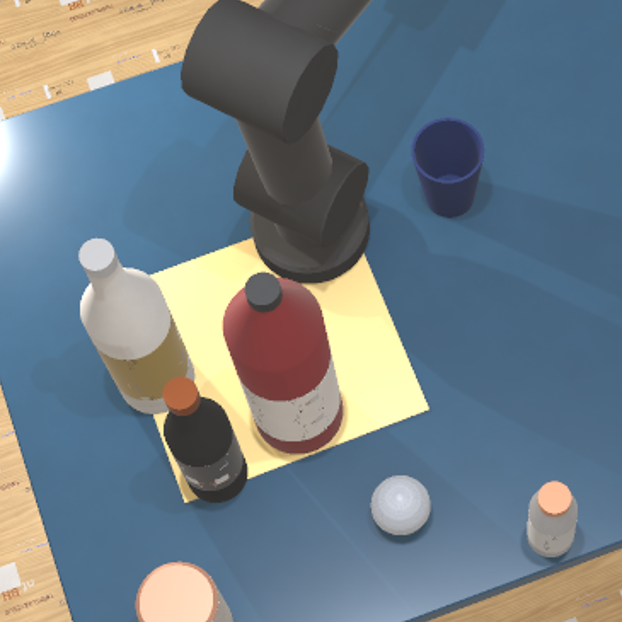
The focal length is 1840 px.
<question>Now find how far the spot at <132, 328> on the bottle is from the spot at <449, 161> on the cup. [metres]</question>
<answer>My estimate is 0.41 m.</answer>
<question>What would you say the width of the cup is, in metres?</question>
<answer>Around 0.06 m, I'd say.</answer>
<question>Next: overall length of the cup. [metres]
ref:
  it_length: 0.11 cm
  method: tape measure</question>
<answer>It looks closer to 0.11 m, so I'd double-check that 0.11 cm.</answer>
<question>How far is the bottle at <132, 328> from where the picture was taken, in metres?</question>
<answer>1.64 m or so.</answer>
